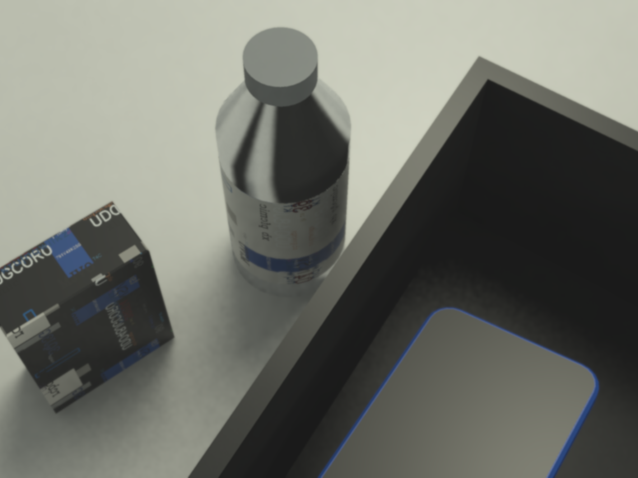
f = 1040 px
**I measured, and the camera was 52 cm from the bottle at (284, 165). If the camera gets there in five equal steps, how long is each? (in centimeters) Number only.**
10.4

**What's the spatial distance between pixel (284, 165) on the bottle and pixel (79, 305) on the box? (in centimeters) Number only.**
12.5

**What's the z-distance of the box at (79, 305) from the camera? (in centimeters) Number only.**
52.8

